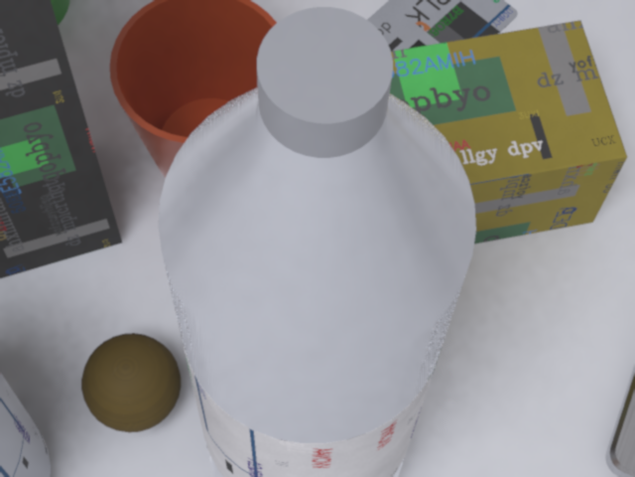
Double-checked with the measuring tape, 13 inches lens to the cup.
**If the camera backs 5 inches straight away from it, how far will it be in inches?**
18 inches

